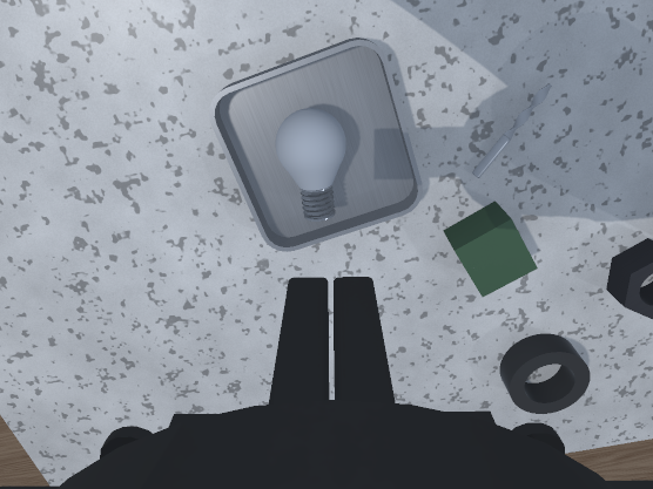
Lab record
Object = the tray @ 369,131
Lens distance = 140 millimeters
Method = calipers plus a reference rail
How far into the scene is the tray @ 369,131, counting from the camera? 140 millimeters
